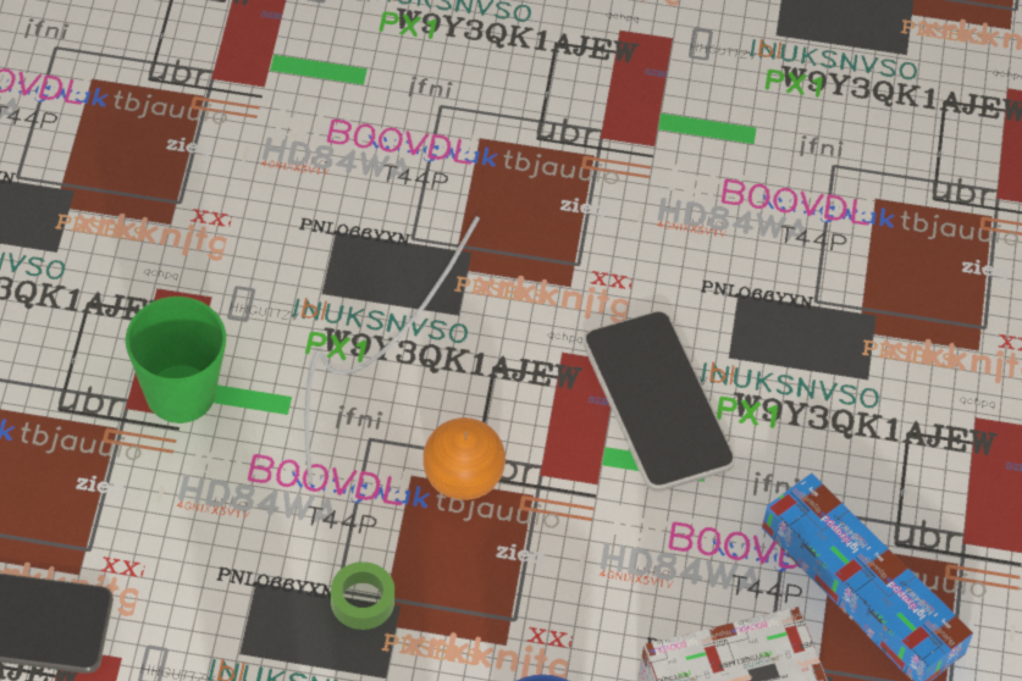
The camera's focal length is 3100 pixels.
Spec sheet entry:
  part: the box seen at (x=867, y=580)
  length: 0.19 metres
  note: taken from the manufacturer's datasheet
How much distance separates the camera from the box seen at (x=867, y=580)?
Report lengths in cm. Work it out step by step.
Real size ≈ 19.0 cm (your figure)
Endpoints: (782, 496), (950, 664)
Size in pixels = √((950 - 782)² + (664 - 496)²) = 238 px
Depth = focal length · real size / size in pixels = 3100 · 19.0 / 238 = 247.5 cm
